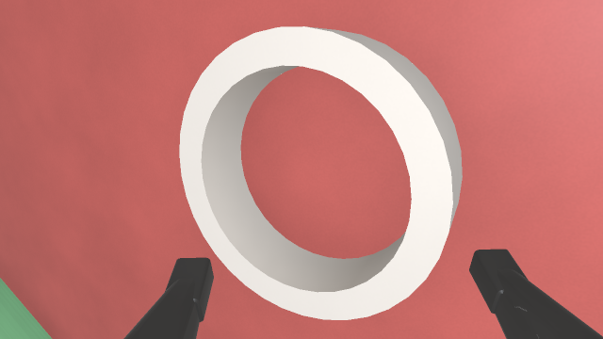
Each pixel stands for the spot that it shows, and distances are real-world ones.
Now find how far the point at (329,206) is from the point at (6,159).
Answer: approx 240 mm
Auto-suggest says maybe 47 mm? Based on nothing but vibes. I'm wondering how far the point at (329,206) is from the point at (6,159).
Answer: Around 240 mm, point to point.
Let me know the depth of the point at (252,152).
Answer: About 155 mm.
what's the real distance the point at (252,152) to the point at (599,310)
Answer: 127 mm or so.
